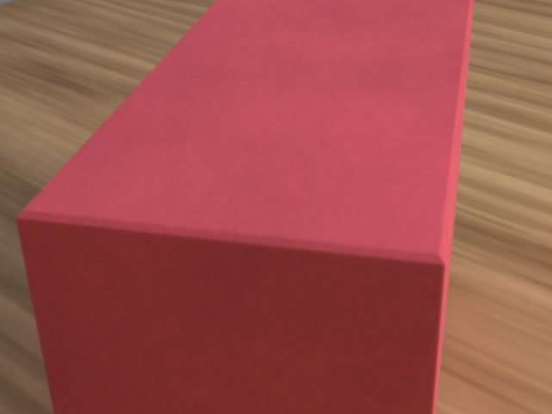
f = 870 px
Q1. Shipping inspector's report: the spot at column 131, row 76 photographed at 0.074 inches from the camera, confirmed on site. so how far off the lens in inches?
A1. 0.074 inches can't be right. It looks like about 14.1 inches.

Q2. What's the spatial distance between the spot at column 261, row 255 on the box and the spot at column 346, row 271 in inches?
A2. About 0.4 inches.

